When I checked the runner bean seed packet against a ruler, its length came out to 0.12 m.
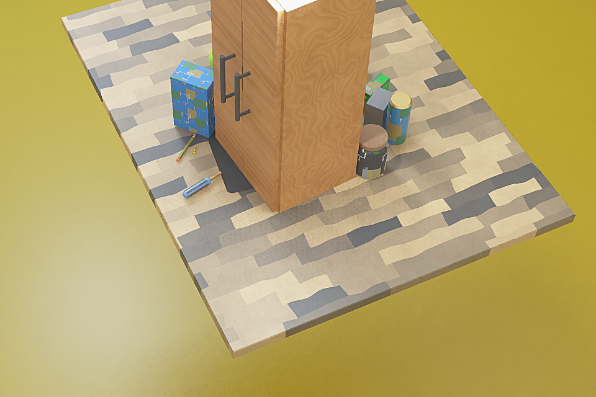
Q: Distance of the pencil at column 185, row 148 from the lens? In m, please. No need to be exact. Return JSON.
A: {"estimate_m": 2.6}
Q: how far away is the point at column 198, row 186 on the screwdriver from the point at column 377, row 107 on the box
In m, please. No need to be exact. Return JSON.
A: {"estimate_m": 0.5}
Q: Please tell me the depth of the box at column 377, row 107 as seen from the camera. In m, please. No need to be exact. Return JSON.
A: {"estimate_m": 2.6}
